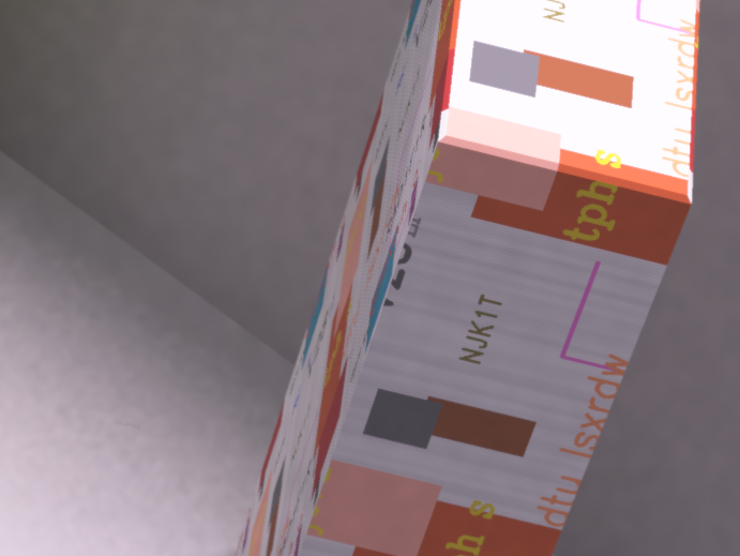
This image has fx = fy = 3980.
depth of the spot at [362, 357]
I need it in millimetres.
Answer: 587 mm
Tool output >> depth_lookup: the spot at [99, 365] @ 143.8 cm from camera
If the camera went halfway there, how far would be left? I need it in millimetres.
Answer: 719 mm
